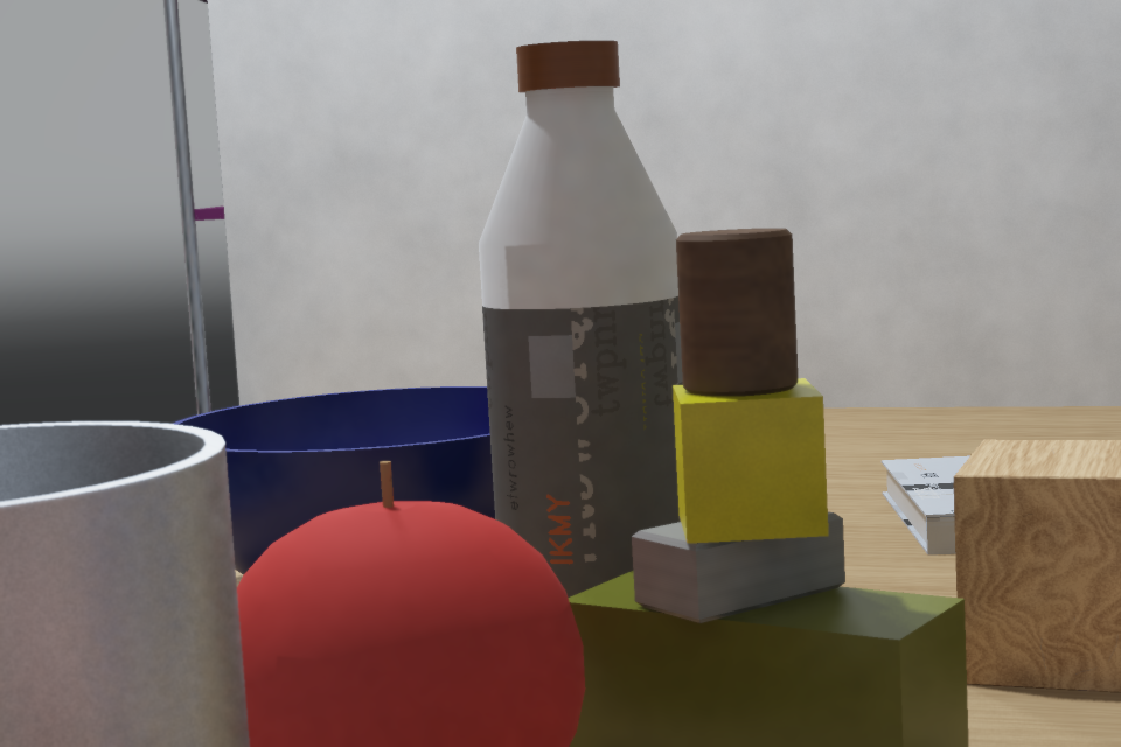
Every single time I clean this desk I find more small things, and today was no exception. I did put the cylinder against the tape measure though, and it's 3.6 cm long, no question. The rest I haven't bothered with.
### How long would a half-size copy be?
That comes to 1.8 cm.

